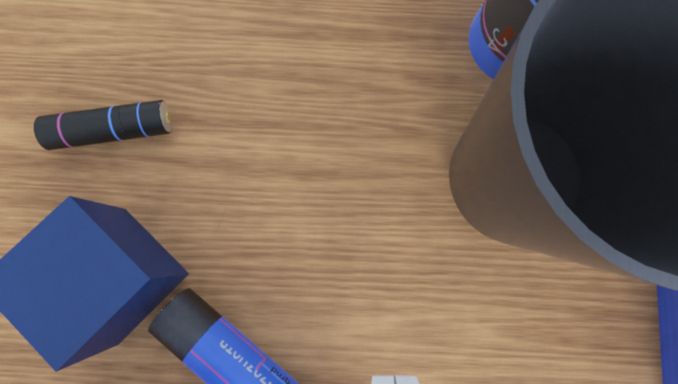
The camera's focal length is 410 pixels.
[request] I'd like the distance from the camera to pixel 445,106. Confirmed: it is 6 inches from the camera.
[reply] 6 inches
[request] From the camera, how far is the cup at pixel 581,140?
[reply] About 6 inches
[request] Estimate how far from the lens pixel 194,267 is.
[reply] About 6 inches
